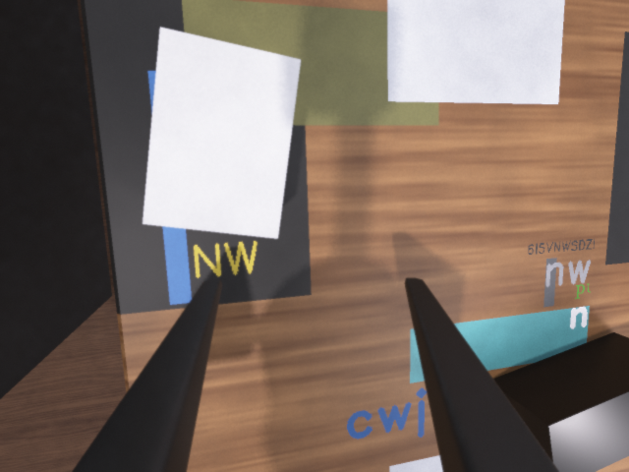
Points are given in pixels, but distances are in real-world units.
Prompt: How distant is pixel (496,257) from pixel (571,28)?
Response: 119 millimetres

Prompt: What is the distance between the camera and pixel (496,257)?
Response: 189 millimetres

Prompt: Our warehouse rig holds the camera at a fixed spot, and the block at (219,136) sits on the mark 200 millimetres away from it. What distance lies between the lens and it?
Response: 200 millimetres

